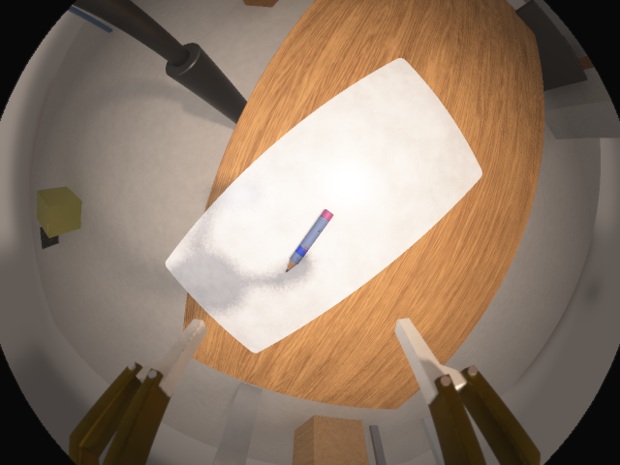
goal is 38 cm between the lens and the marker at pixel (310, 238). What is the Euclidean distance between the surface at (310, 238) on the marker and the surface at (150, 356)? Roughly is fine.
219 cm
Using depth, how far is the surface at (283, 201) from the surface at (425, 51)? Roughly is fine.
44 cm
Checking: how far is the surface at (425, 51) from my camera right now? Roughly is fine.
26 cm
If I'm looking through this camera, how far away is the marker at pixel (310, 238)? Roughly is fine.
33 cm
